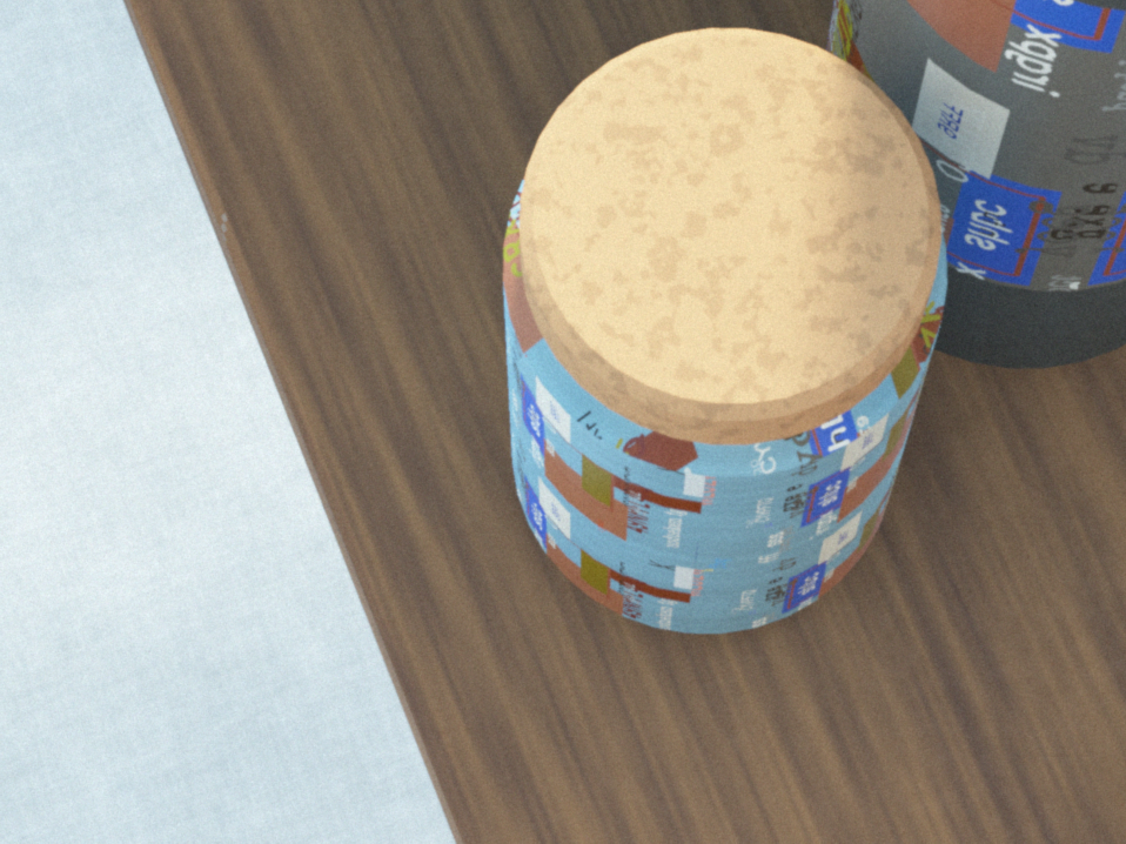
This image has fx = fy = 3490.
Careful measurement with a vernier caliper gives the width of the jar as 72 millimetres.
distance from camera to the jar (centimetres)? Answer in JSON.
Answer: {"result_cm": 55.8}
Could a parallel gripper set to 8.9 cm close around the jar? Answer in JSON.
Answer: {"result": true}
